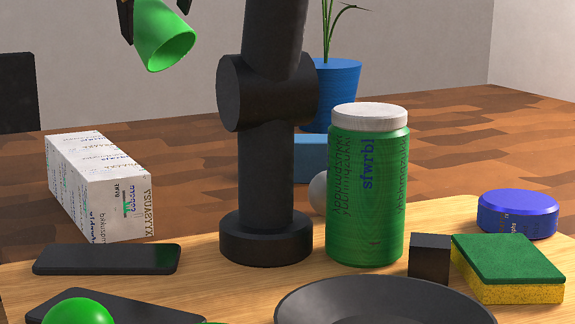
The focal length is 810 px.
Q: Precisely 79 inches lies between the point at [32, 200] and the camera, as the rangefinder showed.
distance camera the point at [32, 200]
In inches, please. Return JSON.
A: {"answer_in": 79}
